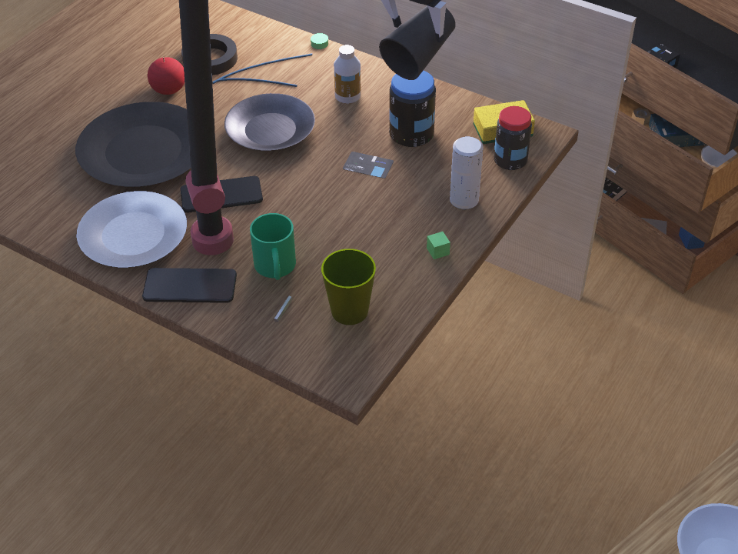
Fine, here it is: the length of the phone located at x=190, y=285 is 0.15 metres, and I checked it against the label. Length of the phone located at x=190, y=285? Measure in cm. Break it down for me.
True size ≈ 15.0 cm, as given
Answer: 15.0 cm
